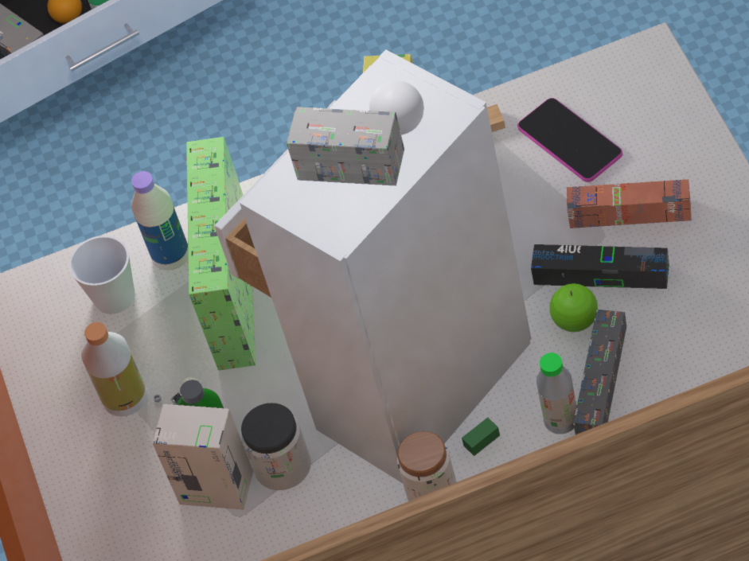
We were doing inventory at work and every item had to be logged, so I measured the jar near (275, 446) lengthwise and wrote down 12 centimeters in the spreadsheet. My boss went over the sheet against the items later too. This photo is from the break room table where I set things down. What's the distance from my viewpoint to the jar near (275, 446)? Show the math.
Actual size = 12.0 cm (from the question)
Edges: (259, 405), (291, 487)
Apparent size = √((291 − 259)² + (487 − 405)²) = 88 px
Focal length ≈ 2450 px
Depth = focal length × actual size / apparent size = 2450 × 12.0 / 88 = 334.1 cm
